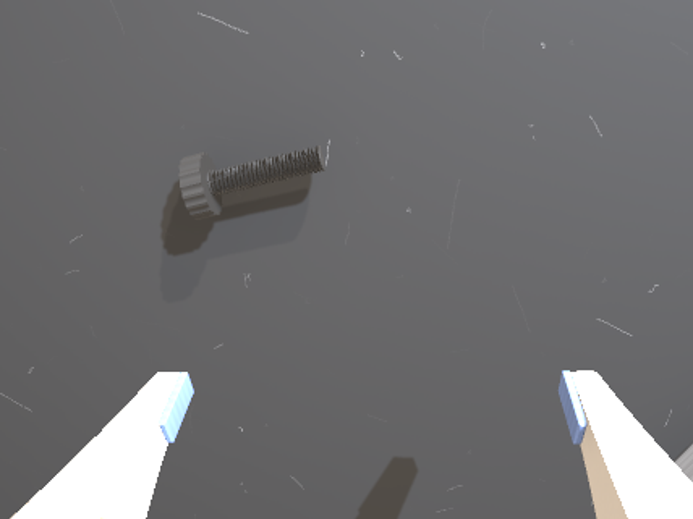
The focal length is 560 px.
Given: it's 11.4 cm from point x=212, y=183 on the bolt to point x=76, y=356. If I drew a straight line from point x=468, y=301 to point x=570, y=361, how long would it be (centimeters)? 5.8
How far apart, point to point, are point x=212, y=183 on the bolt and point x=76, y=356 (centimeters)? 11.4
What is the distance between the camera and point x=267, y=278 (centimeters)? 22.7
